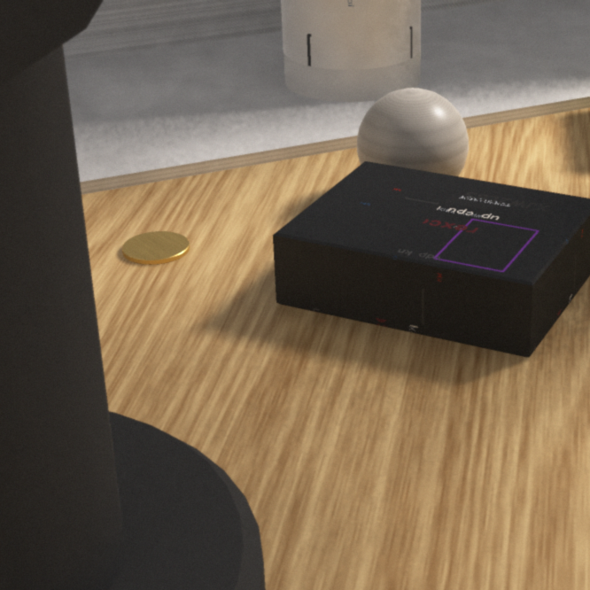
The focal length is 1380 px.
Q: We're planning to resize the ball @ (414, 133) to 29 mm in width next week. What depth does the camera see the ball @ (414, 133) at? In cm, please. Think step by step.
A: True size ≈ 4.0 cm
Endpoints: (361, 122), (467, 135)
Size in pixels = √((467 − 361)² + (135 − 122)²) = 107 px
Depth = focal length × true size / size in pixels = 1380 × 4.0 / 107 = 51.6 cm
